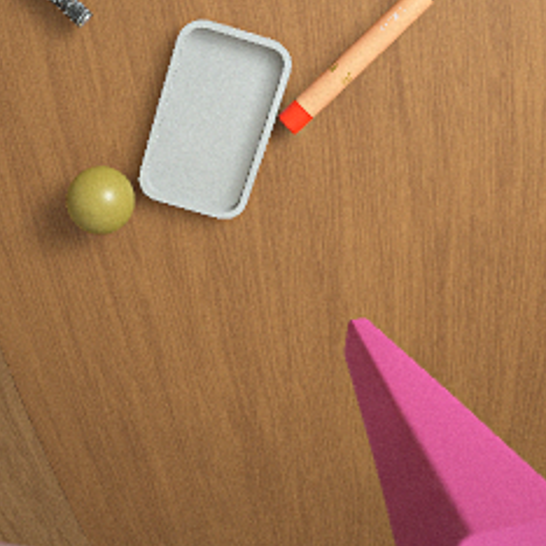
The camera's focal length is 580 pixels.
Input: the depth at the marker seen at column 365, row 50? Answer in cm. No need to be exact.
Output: 30 cm
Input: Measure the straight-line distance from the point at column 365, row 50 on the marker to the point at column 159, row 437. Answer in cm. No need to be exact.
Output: 32 cm
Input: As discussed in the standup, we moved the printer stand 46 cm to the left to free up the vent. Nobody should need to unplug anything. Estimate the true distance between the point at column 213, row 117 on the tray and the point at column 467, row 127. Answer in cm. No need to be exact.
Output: 16 cm
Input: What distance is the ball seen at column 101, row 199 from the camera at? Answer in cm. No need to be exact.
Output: 30 cm
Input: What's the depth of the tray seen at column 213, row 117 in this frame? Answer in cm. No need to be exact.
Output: 32 cm
